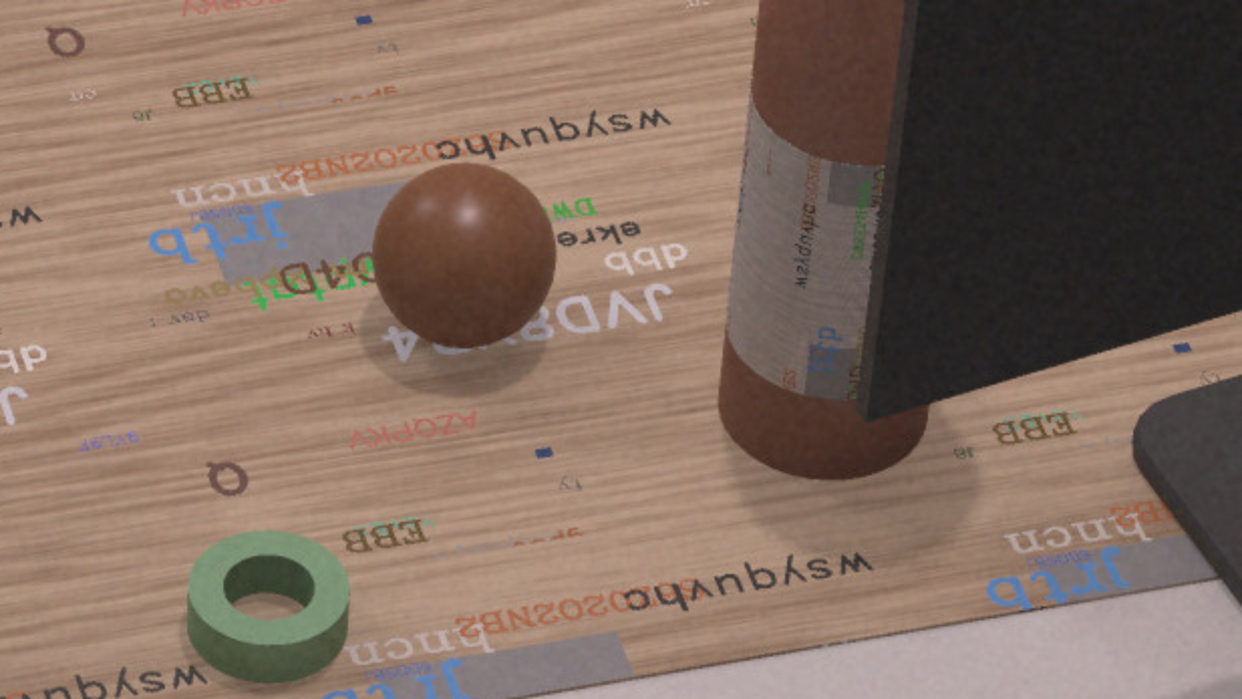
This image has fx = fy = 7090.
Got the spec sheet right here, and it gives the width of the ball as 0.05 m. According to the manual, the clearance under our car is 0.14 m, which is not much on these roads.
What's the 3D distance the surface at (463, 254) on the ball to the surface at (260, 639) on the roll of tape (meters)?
0.13 m
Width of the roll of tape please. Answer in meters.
0.04 m
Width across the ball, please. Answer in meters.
0.05 m
